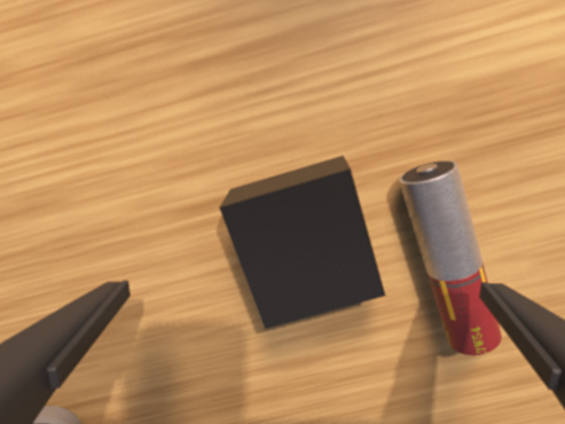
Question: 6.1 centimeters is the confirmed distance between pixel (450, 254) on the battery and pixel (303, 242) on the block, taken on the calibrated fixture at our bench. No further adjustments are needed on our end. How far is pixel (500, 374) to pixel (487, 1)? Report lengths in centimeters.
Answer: roughly 17.9 centimeters

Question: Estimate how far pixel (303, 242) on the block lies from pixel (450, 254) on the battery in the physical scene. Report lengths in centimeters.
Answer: 6.1 centimeters

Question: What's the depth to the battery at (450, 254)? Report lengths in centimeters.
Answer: roughly 16.5 centimeters

